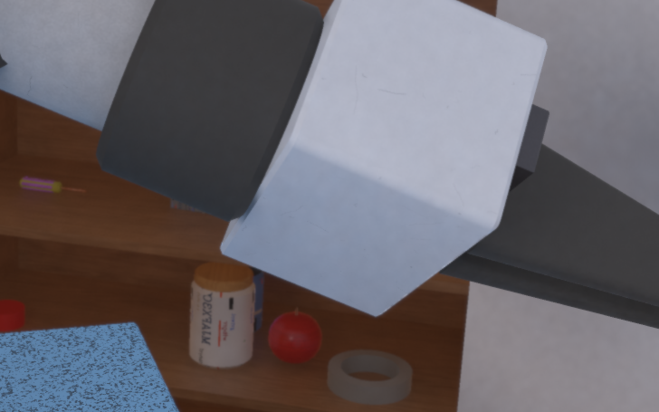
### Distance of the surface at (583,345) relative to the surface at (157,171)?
about 27.6 centimeters

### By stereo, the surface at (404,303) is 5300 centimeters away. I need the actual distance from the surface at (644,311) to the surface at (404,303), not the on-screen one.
about 132.8 centimeters

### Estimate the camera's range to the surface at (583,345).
about 52.3 centimeters

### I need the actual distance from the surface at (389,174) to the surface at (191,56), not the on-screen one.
about 6.2 centimeters

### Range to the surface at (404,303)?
5300 centimeters can't be right. It looks like about 167.8 centimeters.

